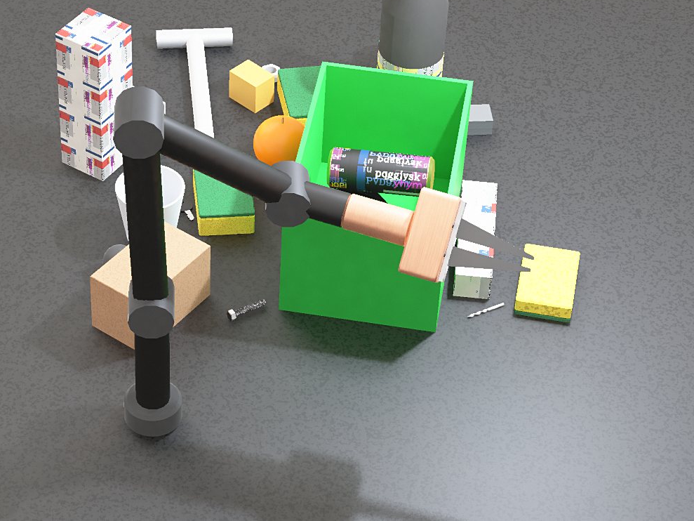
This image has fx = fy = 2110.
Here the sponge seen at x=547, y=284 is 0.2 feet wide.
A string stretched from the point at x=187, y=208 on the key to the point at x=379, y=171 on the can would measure 0.8 feet.
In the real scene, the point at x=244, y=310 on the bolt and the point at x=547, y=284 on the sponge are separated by 1.1 feet, point to point.
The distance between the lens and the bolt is 7.5 feet.
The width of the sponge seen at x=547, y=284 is 0.2 feet.
